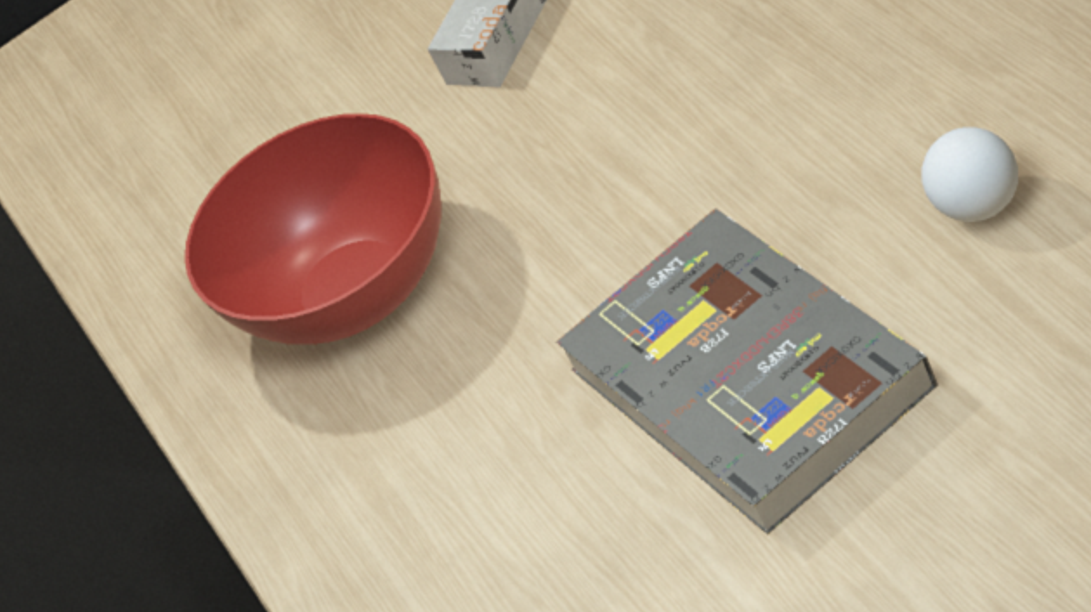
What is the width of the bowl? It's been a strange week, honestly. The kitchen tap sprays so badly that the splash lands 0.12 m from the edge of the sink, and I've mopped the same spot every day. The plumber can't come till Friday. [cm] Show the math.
Depth ≈ 162.2 cm
Edges: (188, 276), (439, 192)
Apparent size = √((439 − 188)² + (276 − 192)²) = 265 px
Focal length ≈ 2430 px
Physical size = depth × apparent size ÷ focal length = 162.2 × 265 ÷ 2430 = 17.7 cm
